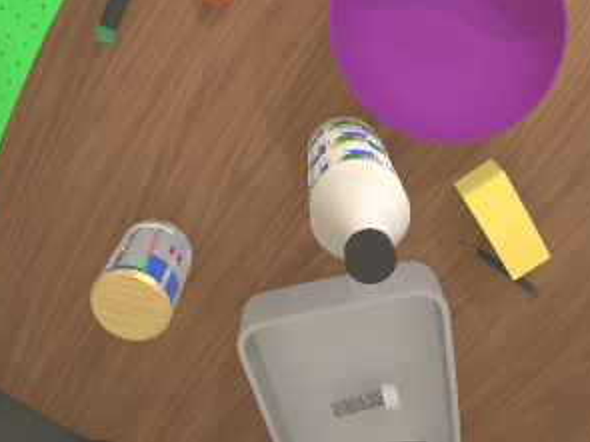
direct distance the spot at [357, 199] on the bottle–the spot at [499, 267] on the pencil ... 27.3 centimetres.
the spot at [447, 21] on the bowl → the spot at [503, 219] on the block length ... 18.7 centimetres.
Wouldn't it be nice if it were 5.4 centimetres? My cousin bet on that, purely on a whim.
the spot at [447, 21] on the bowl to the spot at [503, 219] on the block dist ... 18.7 centimetres.
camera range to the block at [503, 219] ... 48.7 centimetres.
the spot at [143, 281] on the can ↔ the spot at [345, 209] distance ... 19.2 centimetres.
